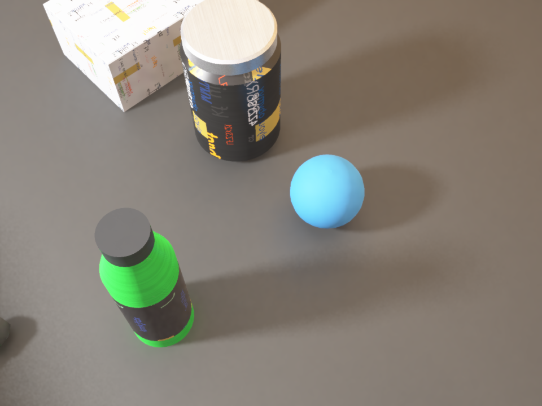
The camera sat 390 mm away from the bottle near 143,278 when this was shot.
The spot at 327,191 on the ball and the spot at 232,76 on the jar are 120 mm apart.
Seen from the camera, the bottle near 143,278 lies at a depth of 390 mm.
